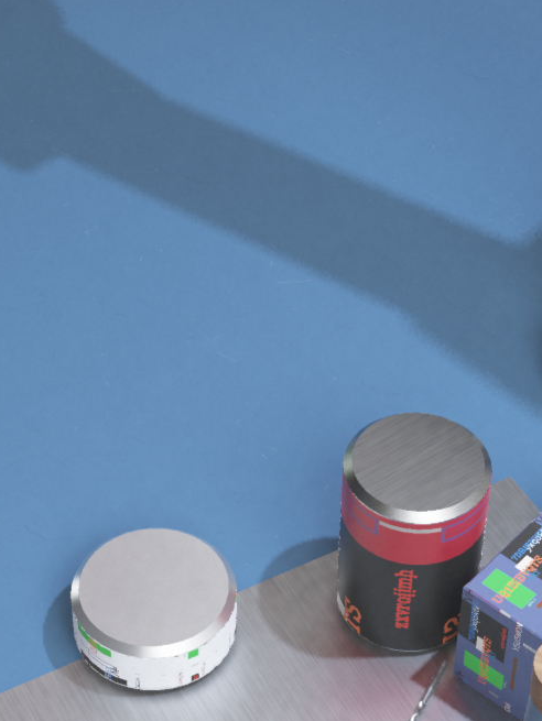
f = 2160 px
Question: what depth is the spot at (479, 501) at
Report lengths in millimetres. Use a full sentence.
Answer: The depth of the spot at (479, 501) is 1058 mm.

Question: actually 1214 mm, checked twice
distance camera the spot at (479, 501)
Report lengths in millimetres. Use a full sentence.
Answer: The spot at (479, 501) is at a depth of 1214 mm.

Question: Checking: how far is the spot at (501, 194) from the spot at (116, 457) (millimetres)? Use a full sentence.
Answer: The direct distance between the spot at (501, 194) and the spot at (116, 457) works out to 377 mm.

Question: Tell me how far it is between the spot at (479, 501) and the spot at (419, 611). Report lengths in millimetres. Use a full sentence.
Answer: The vector from the spot at (479, 501) to the spot at (419, 611) has a length of 86 mm.

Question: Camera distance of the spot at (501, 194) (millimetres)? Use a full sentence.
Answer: Relative to the camera, the spot at (501, 194) sits at a depth of 1587 mm.

